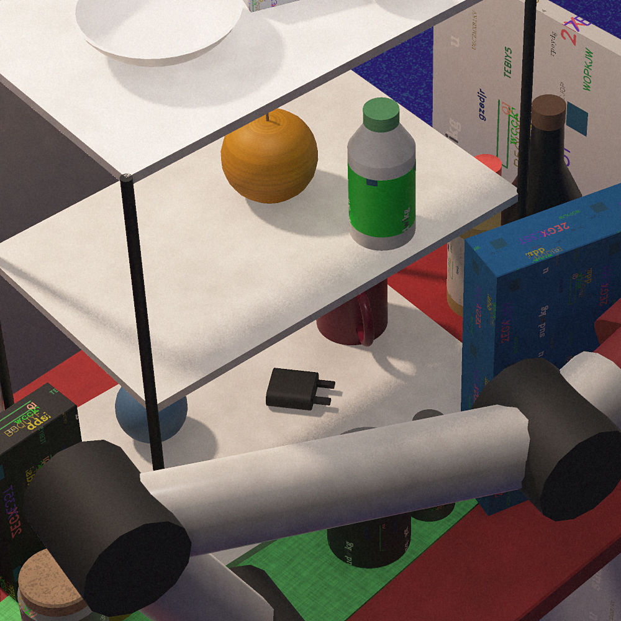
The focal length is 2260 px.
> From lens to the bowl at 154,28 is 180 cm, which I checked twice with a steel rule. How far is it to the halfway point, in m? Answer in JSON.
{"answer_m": 0.9}
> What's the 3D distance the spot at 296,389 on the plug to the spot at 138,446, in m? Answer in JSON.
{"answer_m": 0.16}
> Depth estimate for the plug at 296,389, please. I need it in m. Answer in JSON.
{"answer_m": 2.17}
